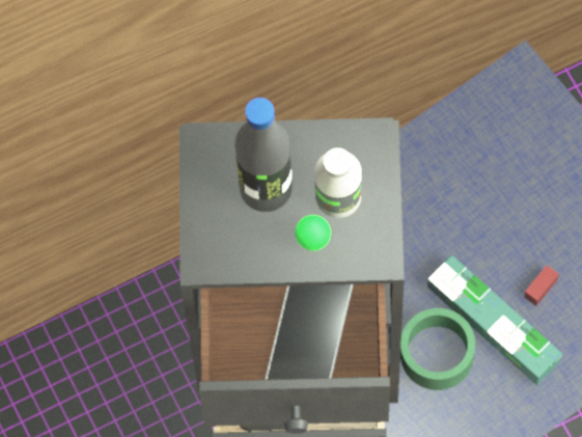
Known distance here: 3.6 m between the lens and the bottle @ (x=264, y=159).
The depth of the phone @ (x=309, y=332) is 3.87 m.
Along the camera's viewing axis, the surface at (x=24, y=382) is 4.25 m out.
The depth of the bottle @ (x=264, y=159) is 3.6 m.
